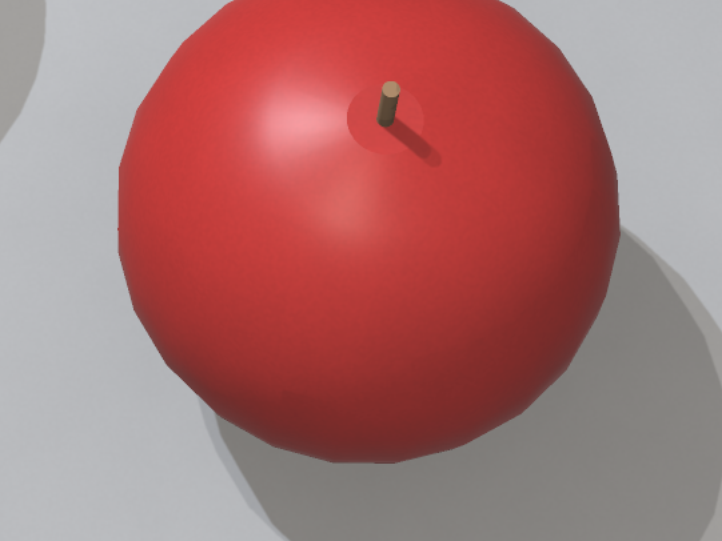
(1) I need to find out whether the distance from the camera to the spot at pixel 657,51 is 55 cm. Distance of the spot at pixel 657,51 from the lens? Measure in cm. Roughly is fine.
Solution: Around 51 cm.
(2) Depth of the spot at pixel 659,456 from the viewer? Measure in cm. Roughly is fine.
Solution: Approximately 49 cm.
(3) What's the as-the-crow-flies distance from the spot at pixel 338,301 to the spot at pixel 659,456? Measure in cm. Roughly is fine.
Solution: Looks like 8 cm.
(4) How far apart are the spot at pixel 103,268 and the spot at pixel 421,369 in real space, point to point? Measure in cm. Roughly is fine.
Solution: Looks like 8 cm.
